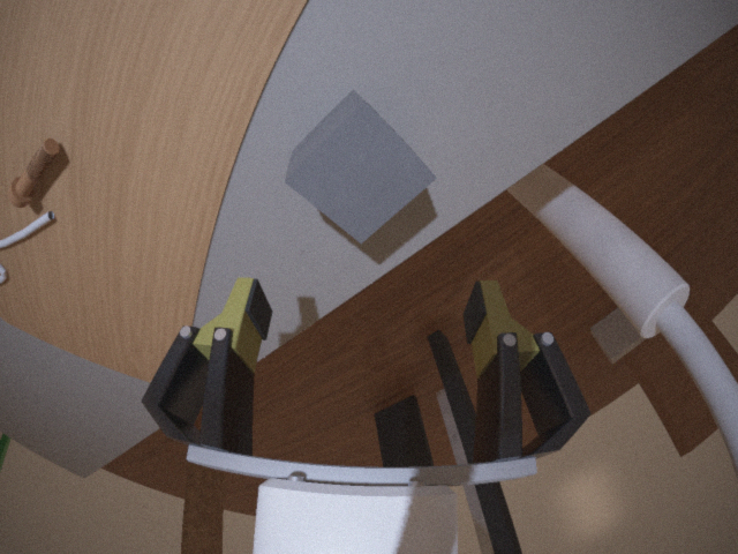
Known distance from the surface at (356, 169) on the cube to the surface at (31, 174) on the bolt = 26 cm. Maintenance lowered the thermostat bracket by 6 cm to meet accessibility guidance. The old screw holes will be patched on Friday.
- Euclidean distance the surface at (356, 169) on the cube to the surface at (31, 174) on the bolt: 26 cm
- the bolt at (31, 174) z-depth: 14.8 cm
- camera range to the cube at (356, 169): 16.5 cm
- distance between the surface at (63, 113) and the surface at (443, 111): 28.7 cm
